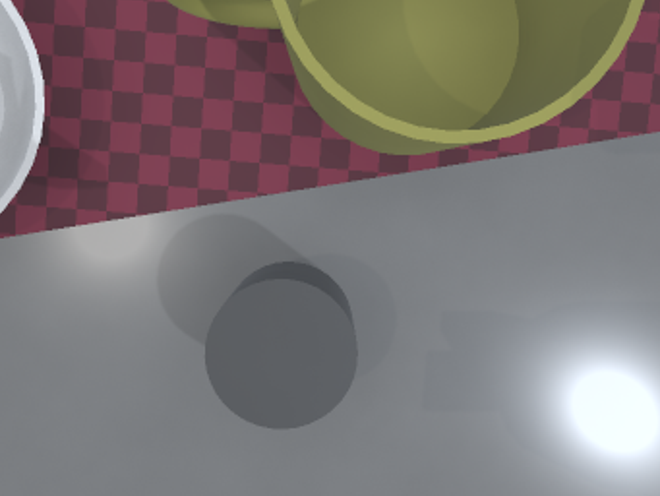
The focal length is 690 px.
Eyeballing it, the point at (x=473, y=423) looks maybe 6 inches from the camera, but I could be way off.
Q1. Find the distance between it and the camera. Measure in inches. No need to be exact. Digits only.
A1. 11

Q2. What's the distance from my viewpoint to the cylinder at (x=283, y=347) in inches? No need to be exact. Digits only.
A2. 9

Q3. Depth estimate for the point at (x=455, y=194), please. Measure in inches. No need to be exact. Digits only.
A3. 11

